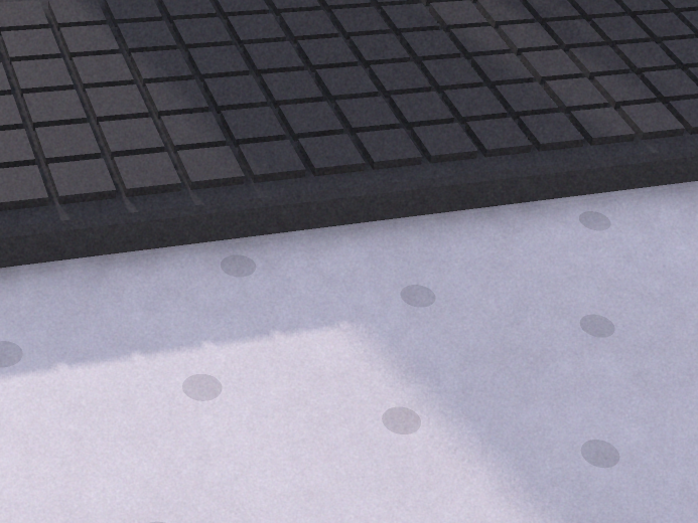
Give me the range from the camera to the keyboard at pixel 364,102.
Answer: Depth: 48.4 cm.
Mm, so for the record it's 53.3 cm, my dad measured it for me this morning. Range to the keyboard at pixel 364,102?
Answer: 53.3 cm.
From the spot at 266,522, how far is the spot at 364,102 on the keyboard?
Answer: Straight line: 18.5 cm.
